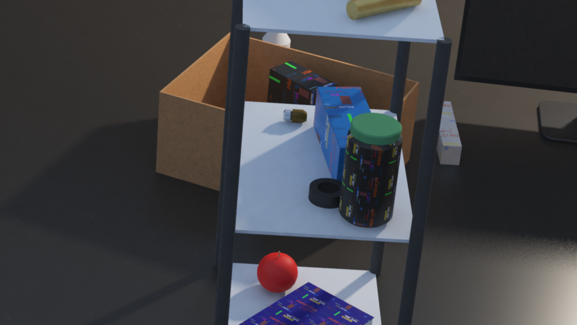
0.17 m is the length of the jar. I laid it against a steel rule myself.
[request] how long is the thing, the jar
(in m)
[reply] 0.17 m.
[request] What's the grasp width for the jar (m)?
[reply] About 0.08 m.
